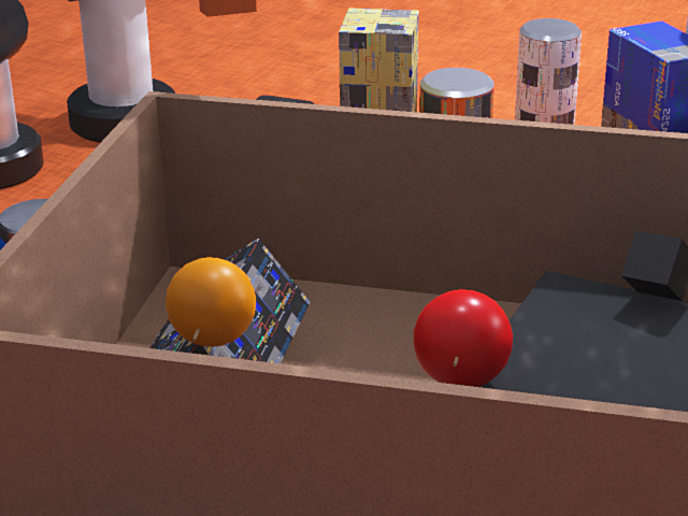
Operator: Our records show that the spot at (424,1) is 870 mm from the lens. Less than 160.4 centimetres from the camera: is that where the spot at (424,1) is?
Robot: yes
